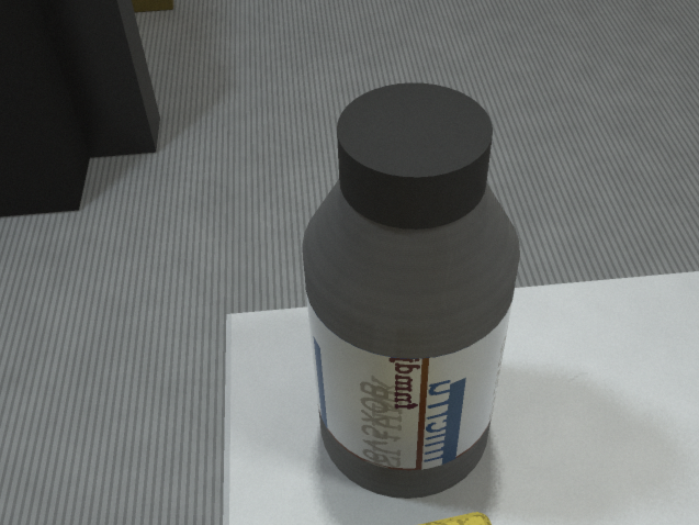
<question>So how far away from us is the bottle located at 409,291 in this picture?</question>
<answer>Approx. 0.158 meters</answer>
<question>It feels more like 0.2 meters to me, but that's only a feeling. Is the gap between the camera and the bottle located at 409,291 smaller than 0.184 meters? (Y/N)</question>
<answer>Y</answer>
